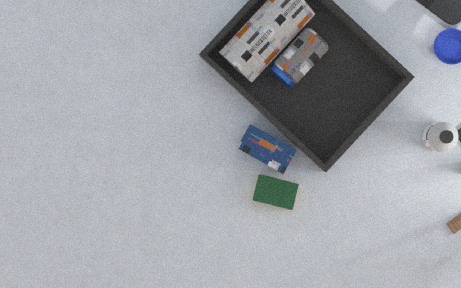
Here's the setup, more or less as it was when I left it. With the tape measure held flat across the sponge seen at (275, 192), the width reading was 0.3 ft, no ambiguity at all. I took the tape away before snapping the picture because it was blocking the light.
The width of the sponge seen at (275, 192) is 0.3 ft.
